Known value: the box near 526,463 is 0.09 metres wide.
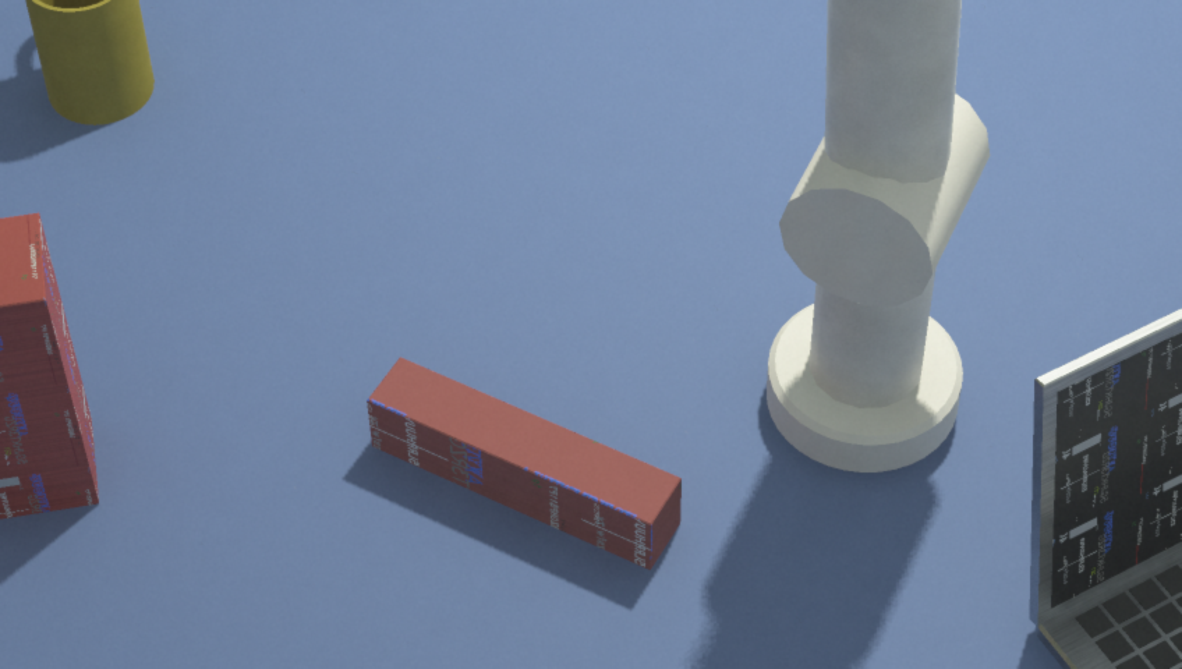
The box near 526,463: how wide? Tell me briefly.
The span of the box near 526,463 from edge to edge is 0.09 metres.
